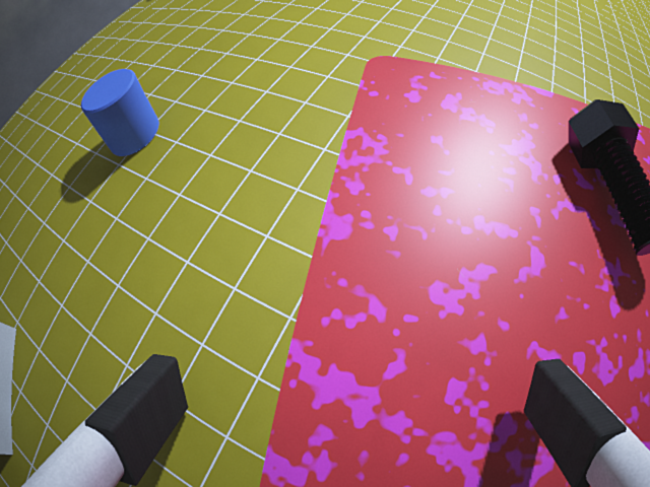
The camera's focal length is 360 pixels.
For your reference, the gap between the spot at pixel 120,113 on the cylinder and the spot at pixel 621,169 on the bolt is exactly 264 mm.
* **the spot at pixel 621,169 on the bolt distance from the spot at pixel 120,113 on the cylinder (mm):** 264
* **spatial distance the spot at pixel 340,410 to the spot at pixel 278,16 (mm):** 277
